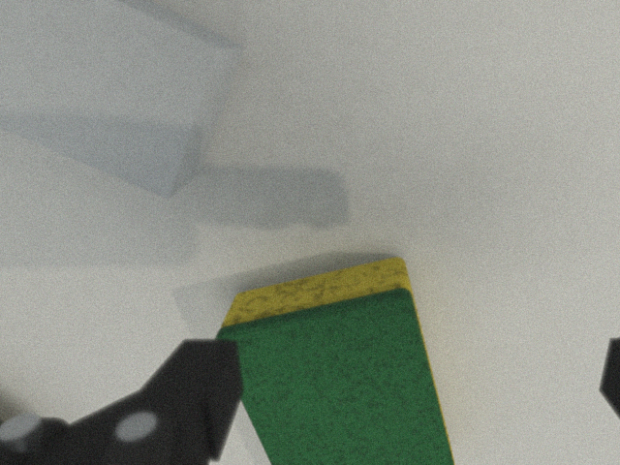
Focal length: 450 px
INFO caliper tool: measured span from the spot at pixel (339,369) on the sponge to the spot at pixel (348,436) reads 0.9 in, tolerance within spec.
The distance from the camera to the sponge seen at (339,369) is 4.5 in.
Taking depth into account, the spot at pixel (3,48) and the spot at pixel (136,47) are 1 in apart.
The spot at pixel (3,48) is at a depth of 3.6 in.
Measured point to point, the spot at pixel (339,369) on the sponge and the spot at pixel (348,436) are 0.9 in apart.
